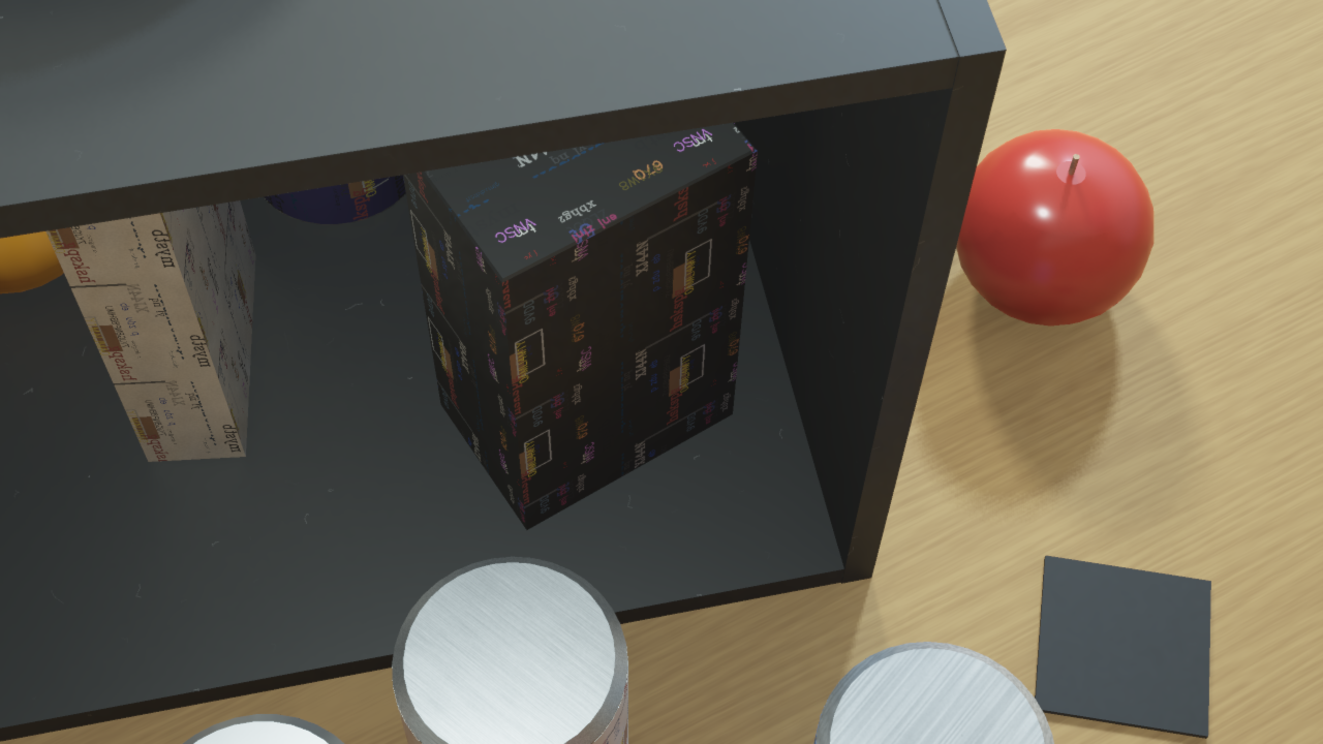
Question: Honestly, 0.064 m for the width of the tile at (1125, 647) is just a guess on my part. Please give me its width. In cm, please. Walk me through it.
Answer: Depth ≈ 71.9 cm
Edges: (1039, 633), (1209, 659)
Size in pixels = √((1209 − 1039)² + (659 − 633)²) = 172 px
Focal length ≈ 1910 px
True size = depth × size in pixels / focal length = 71.9 × 172 / 1910 = 6.5 cm
